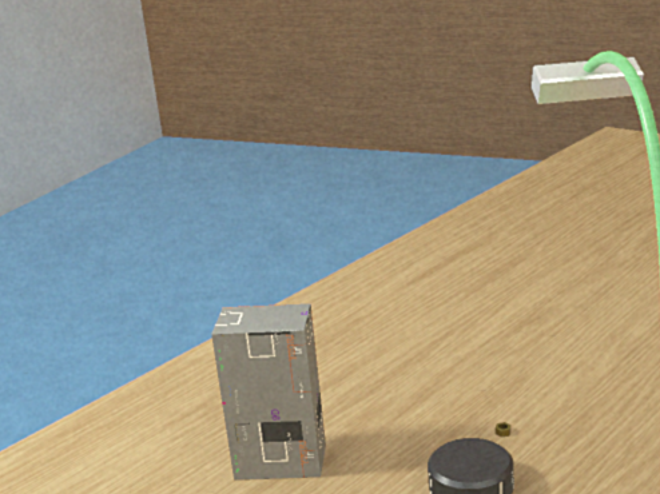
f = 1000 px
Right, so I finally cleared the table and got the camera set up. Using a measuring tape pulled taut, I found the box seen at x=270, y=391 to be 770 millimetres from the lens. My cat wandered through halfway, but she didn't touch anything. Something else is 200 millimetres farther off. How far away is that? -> That comes to 970 millimetres.
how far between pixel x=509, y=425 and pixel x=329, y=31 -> 2585 millimetres
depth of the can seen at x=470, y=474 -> Depth: 735 millimetres.
